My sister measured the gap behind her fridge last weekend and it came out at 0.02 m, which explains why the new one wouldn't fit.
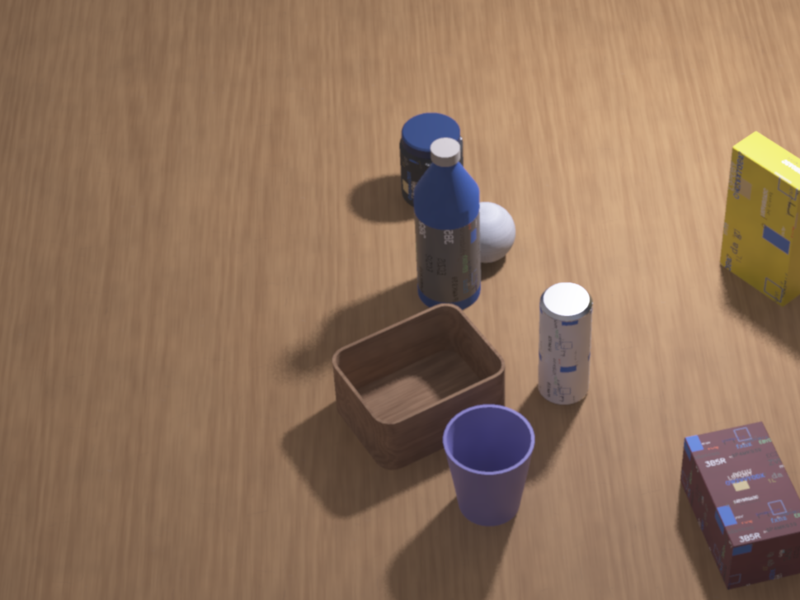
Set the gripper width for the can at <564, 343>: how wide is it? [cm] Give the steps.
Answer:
Distance ≈ 199.2 cm
Edges: (538, 343), (589, 344)
Apparent size = sqrt((589 - 538)^2 + (344 - 343)^2) = 51 px
Focal length ≈ 1980 px
Real size = distance * apparent size / focal length = 199.2 * 51 / 1980 = 5.1 cm
